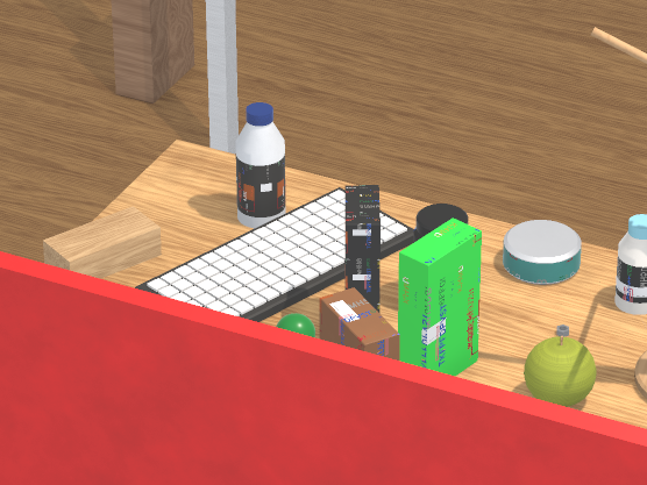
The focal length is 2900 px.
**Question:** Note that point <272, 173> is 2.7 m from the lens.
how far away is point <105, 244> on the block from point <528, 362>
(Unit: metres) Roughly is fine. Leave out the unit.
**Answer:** 0.4

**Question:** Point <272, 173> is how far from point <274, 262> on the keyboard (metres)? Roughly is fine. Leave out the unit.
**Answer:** 0.1

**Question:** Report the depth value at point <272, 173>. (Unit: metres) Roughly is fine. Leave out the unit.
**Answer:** 2.7

